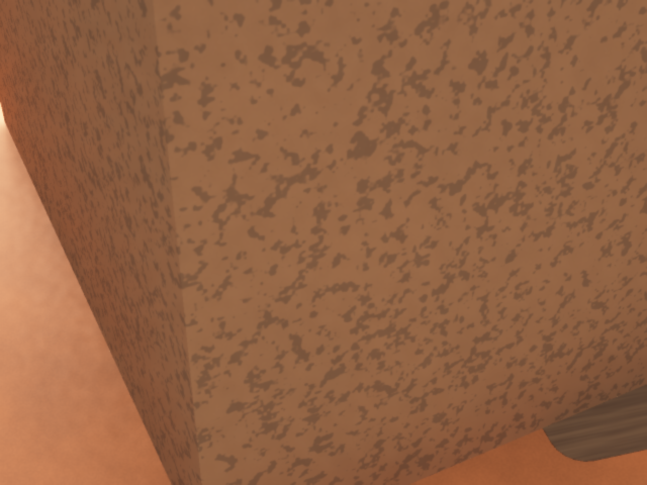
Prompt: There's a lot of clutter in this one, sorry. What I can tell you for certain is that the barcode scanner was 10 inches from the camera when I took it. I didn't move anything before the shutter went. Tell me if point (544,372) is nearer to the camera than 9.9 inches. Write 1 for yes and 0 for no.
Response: 0

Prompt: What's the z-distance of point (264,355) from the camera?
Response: 9.3 inches

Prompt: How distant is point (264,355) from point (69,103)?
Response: 4.2 inches

